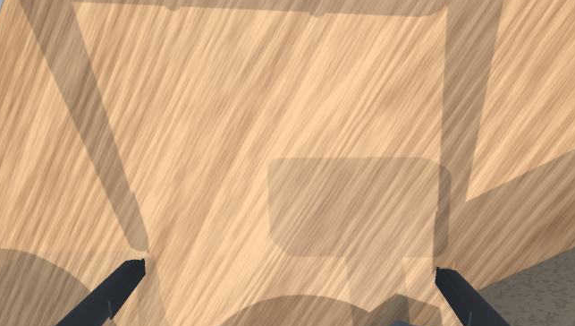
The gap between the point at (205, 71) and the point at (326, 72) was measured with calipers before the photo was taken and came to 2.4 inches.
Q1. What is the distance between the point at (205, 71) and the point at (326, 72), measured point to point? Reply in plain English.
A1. In the real scene, the point at (205, 71) and the point at (326, 72) are separated by 2.4 inches, point to point.

